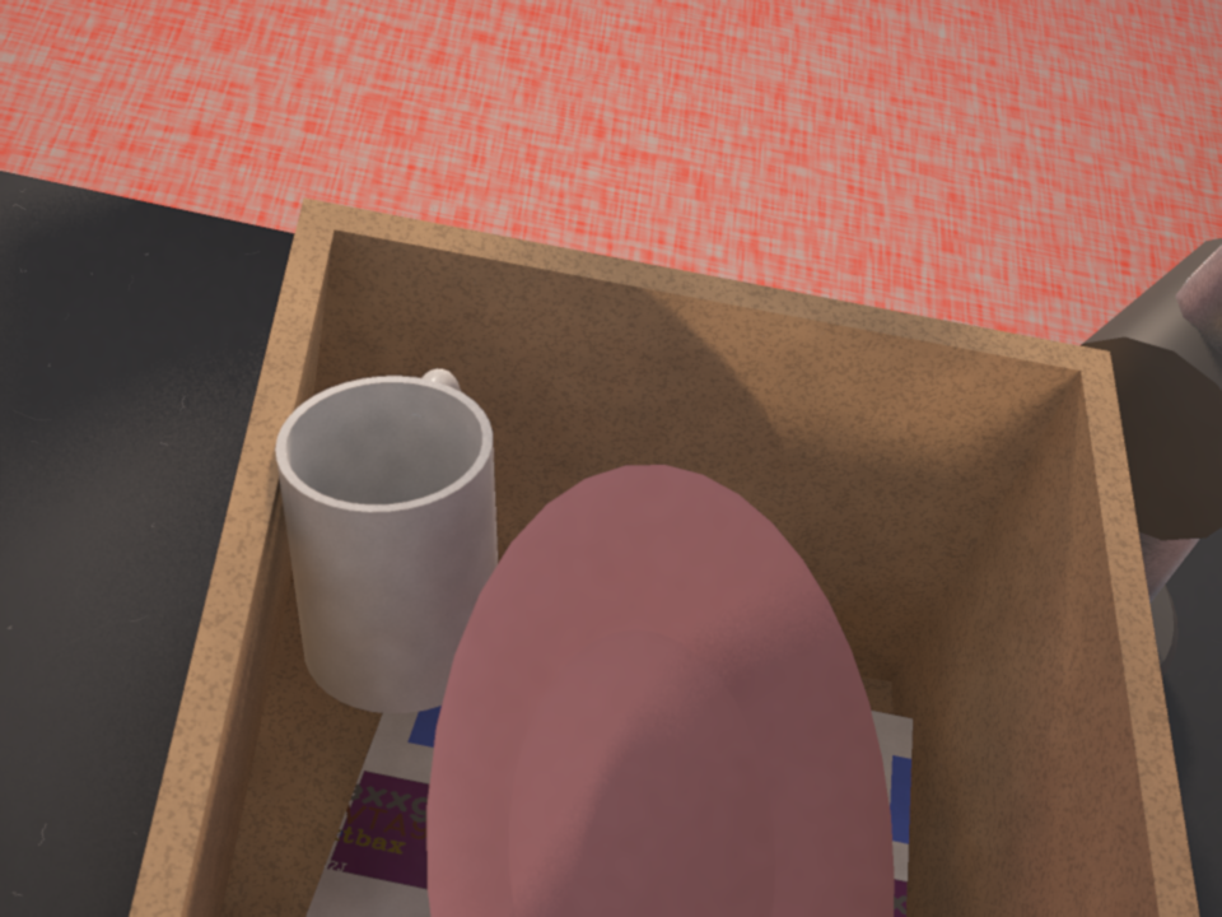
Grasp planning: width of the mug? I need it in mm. 65
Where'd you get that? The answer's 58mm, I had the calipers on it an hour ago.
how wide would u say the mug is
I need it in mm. 58
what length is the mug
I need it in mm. 97
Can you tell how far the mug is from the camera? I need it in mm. 496
